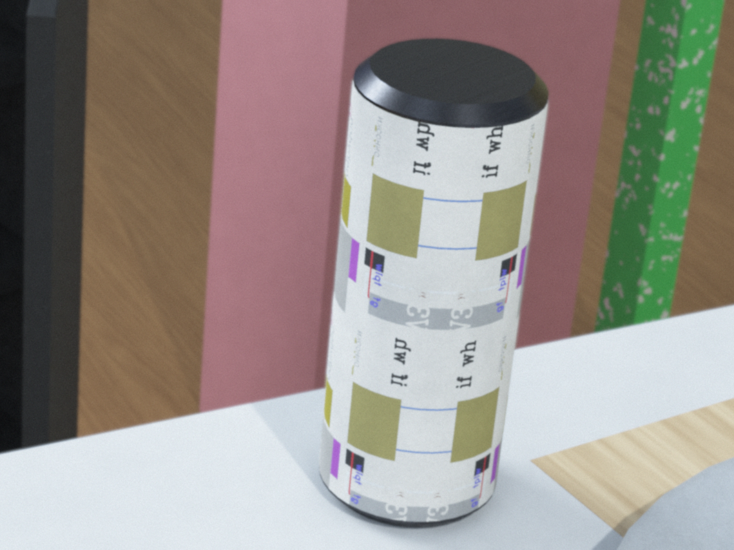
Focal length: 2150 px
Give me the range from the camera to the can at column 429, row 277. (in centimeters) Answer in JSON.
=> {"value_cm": 57.9}
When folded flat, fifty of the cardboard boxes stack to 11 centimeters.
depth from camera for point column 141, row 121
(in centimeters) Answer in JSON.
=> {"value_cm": 275}
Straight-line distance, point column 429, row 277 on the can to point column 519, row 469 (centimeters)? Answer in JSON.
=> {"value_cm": 10}
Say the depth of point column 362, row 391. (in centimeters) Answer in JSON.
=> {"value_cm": 60.3}
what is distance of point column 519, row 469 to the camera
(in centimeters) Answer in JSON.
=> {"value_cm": 65.5}
